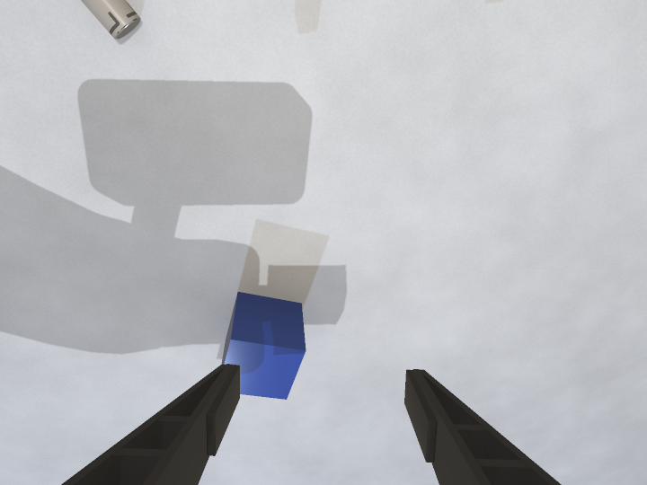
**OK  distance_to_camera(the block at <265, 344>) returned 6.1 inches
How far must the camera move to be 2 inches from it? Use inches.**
That would be 4.1 inches.

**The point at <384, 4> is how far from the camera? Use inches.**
5 inches.

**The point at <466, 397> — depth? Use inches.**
That's 9.4 inches.

